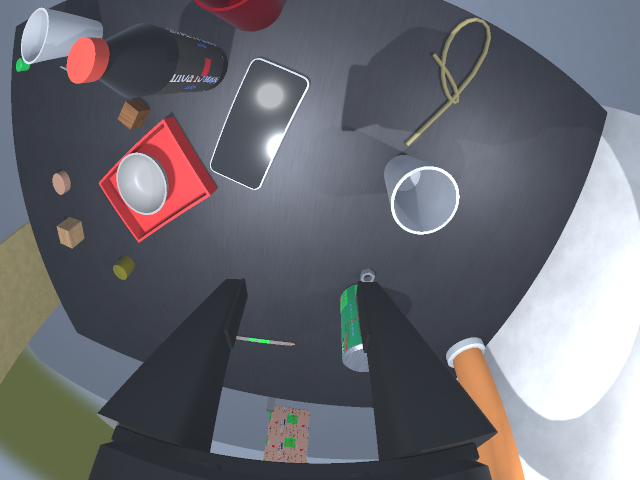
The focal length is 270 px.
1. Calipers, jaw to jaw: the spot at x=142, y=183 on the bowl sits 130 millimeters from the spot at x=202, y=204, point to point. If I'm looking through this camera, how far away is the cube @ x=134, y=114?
333 millimeters
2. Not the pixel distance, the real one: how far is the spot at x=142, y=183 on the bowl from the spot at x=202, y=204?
130 millimeters
